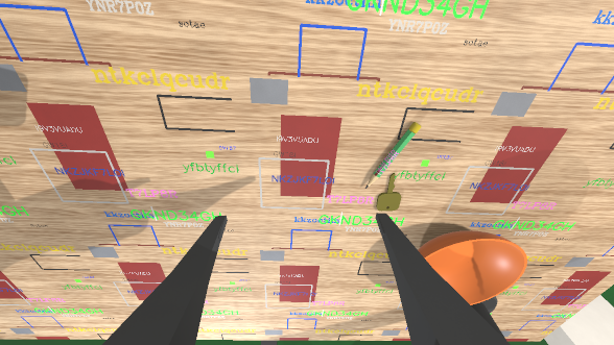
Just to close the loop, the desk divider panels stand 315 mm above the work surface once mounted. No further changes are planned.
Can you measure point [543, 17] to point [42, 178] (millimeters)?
Roughly 490 mm.
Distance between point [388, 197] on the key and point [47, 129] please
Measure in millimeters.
Roughly 352 mm.
